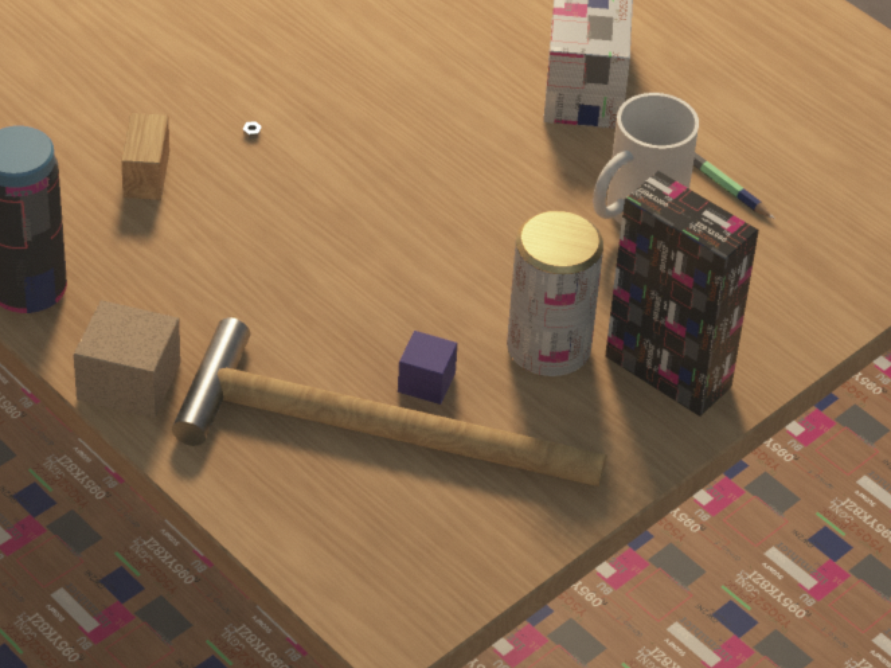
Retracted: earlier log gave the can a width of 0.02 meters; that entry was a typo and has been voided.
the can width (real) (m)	0.06
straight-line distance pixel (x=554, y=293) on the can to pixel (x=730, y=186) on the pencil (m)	0.28
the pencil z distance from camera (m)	2.26
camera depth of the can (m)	2.03
